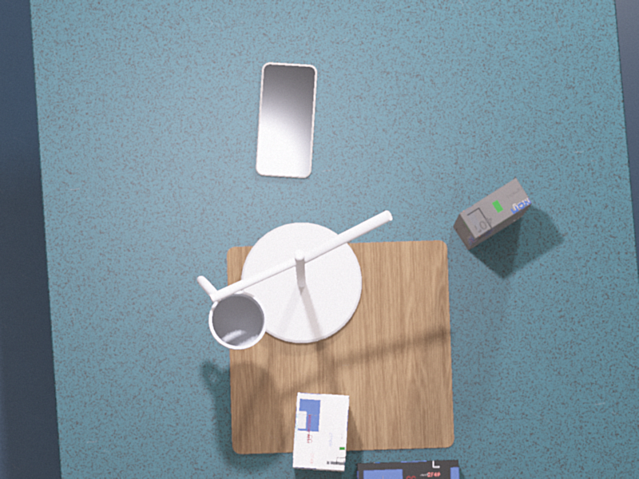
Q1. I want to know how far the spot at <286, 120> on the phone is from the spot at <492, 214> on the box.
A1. It's about 0.34 metres.

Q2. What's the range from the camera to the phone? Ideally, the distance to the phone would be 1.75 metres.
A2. The phone sits about 3.66 metres away.

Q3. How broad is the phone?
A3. Somewhere near 0.07 metres.

